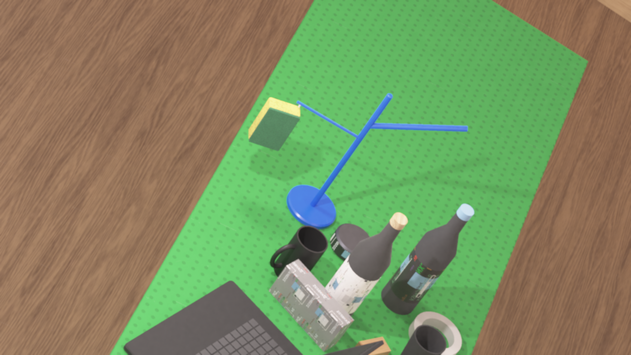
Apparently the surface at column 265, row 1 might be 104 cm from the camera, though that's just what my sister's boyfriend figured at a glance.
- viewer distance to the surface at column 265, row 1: 700 cm
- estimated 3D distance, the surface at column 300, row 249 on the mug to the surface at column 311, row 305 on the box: 12 cm
